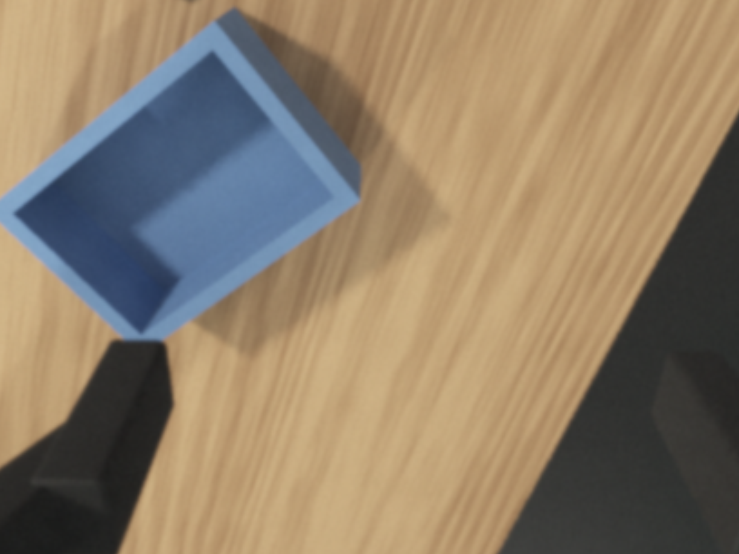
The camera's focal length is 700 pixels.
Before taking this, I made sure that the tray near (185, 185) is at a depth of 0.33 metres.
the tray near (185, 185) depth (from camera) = 0.33 metres
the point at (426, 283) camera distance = 0.36 metres
